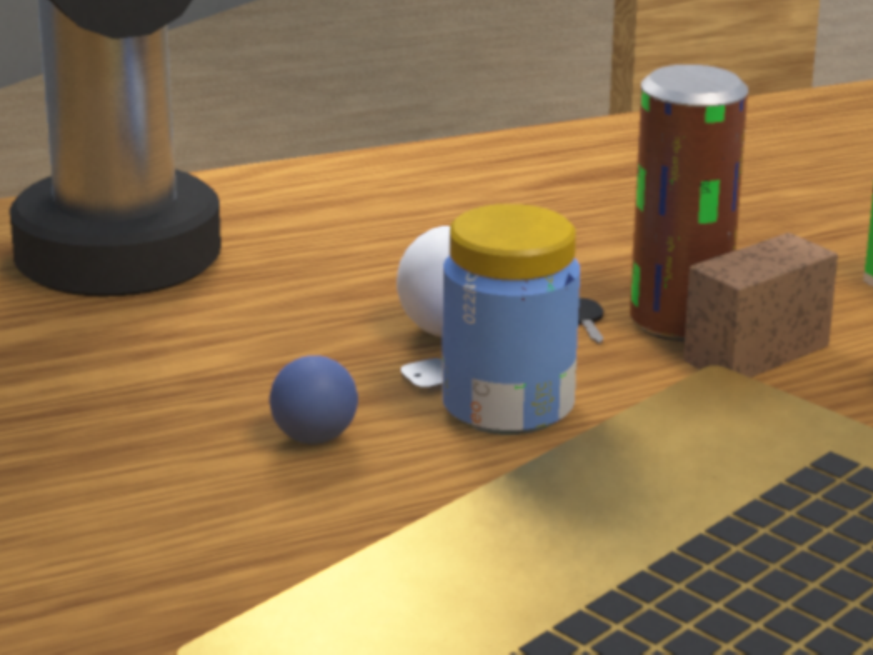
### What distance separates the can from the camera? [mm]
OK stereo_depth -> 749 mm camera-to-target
749 millimetres.

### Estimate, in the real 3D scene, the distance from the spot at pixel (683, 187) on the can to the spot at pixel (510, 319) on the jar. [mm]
~108 millimetres.

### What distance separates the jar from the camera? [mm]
~679 millimetres.

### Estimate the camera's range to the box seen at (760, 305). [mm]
~740 millimetres.

